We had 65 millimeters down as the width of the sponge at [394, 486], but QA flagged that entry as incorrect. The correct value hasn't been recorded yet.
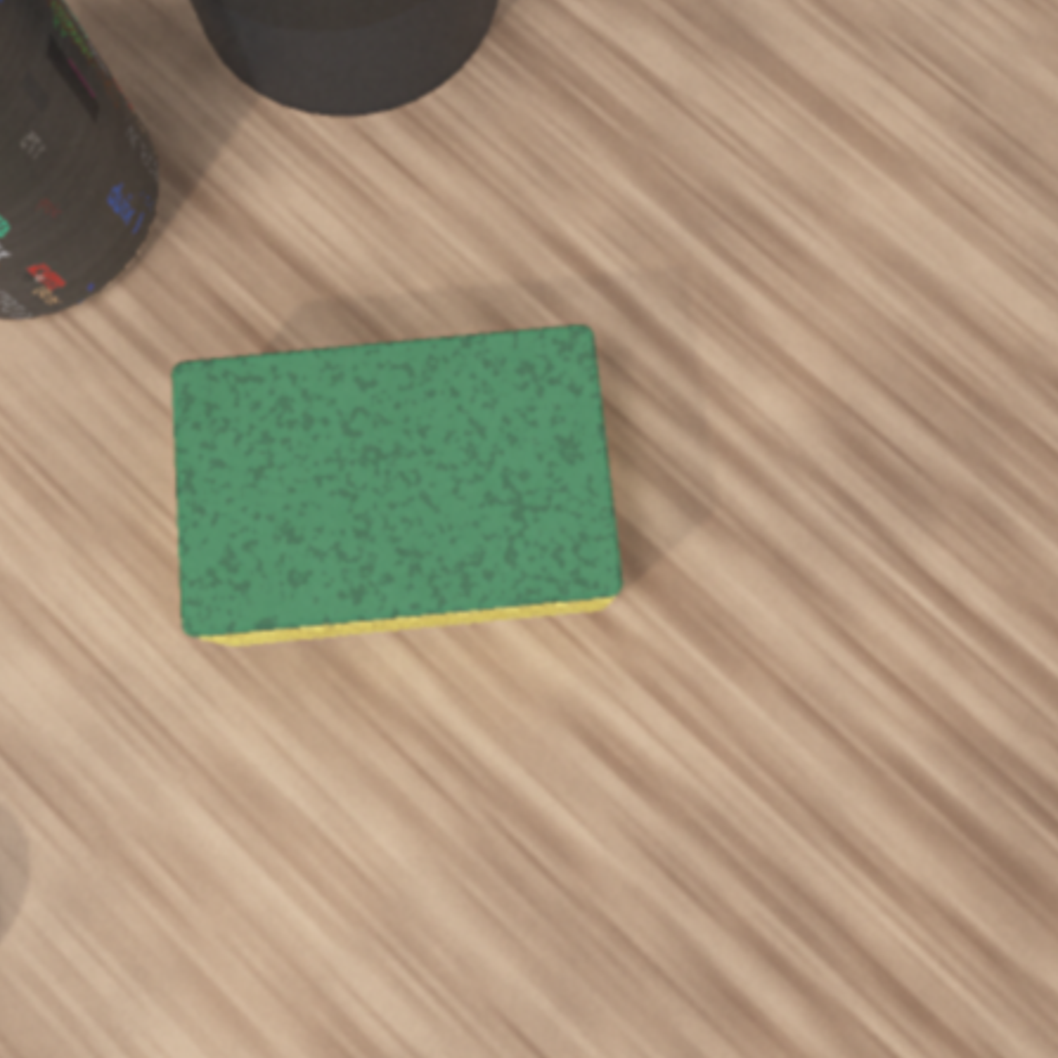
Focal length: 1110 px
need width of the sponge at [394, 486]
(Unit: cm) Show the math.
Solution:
Distance ≈ 25.5 cm
Edge pixels: (378, 344), (404, 627)
Apparent span = √((404 - 378)² + (627 - 344)²) = 284 px
Physical span = distance · apparent span / focal length = 25.5 · 284 / 1110 = 6.5 cm
